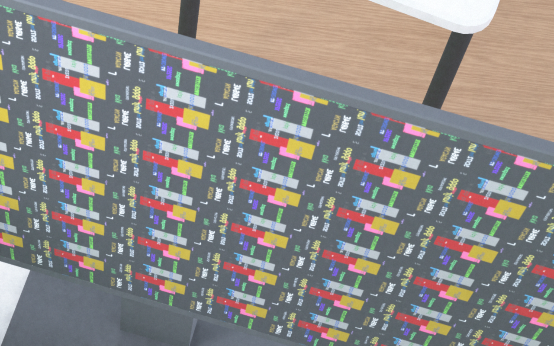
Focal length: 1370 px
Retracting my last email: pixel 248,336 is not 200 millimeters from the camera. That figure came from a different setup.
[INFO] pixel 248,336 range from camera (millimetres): 1071
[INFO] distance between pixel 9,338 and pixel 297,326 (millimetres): 244
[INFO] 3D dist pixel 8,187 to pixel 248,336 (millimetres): 278
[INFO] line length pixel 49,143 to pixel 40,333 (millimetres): 292
